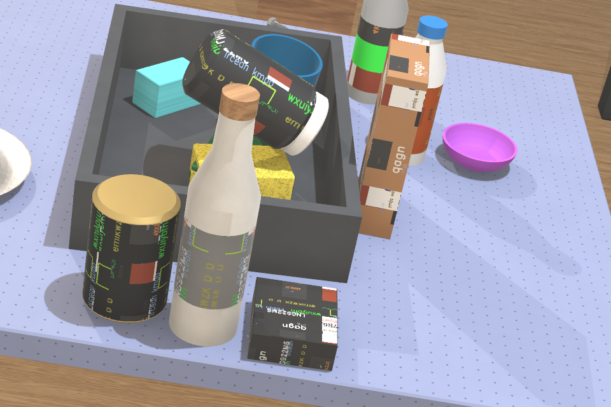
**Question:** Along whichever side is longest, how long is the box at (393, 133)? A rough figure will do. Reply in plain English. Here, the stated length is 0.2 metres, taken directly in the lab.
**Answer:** I'll go with the given 0.2 metres.

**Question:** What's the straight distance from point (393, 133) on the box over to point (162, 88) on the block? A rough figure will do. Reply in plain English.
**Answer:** 0.3 metres

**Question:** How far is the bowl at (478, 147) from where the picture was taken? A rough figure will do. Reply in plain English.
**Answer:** The depth is 1.5 metres.

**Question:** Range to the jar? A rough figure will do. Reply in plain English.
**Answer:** Depth: 1.3 metres.

